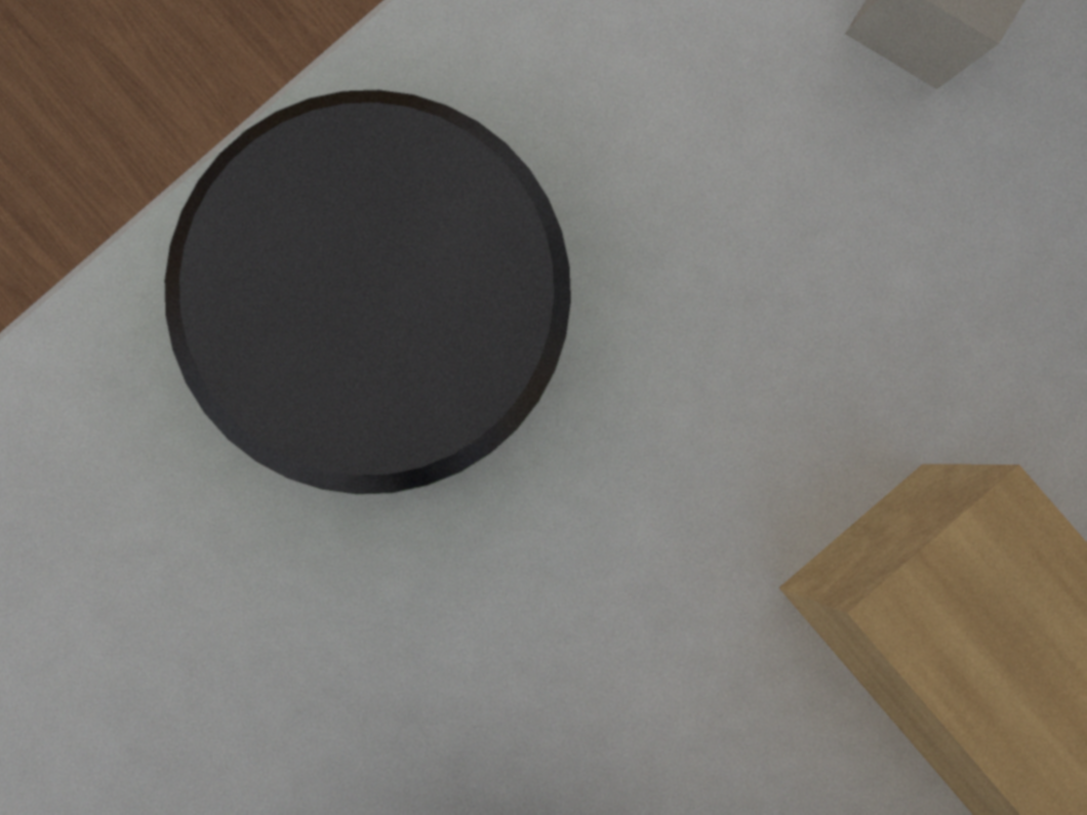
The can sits 25 centimetres from the camera.
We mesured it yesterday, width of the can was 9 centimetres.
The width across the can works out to 9 centimetres.
